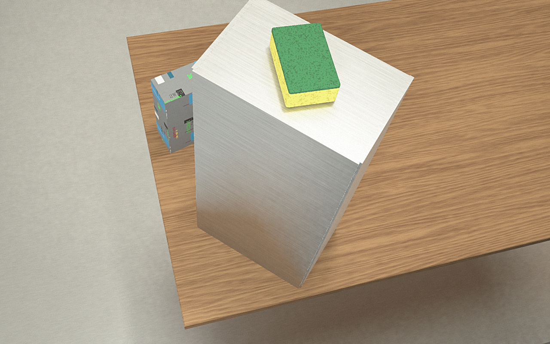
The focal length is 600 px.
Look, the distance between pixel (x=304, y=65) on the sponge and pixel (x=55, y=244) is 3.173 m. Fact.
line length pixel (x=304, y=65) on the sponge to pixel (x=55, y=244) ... 3.173 m.
